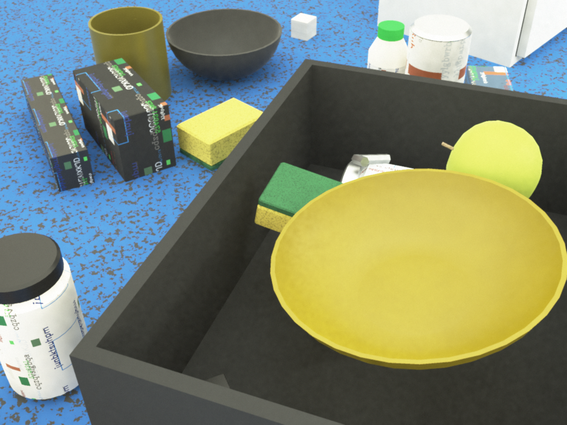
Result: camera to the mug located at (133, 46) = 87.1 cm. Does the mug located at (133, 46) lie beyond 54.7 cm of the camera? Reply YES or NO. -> YES.
